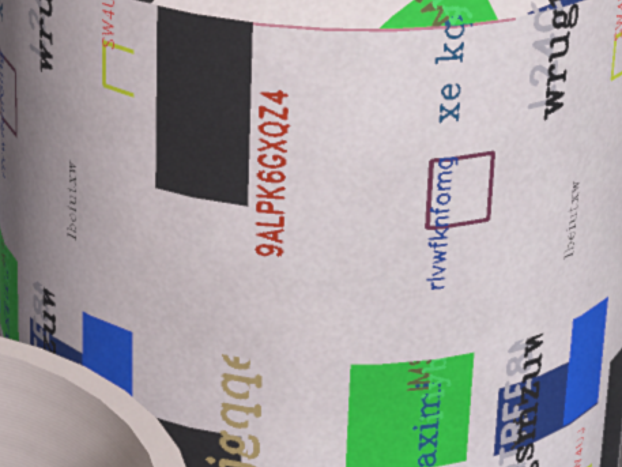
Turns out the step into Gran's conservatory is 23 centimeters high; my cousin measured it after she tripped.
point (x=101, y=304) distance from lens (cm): 32.5
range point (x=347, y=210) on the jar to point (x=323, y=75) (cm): 1.8
